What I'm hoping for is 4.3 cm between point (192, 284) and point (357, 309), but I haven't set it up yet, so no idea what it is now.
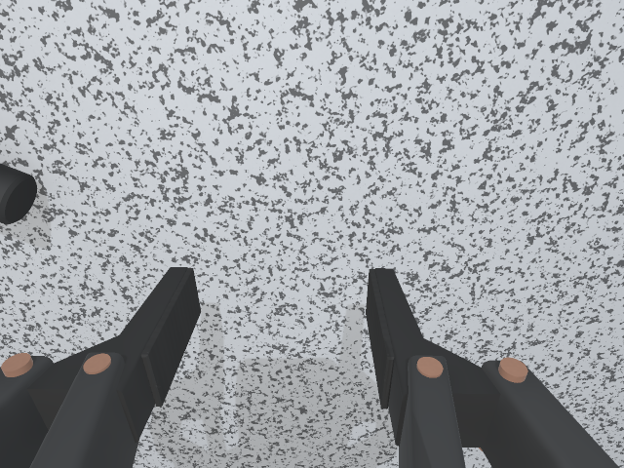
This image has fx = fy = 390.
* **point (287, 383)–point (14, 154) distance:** 13 cm
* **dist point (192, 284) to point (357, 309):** 6.7 cm
